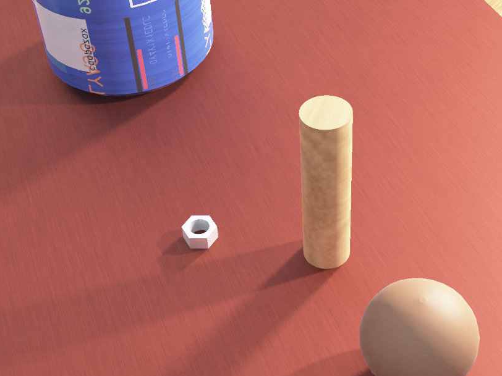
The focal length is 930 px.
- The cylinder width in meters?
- about 0.018 meters
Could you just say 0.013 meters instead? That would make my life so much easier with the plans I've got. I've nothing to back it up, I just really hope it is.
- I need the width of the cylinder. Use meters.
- about 0.018 meters
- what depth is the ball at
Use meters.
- about 0.3 meters
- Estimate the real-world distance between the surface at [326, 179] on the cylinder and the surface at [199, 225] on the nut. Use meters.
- about 0.074 meters
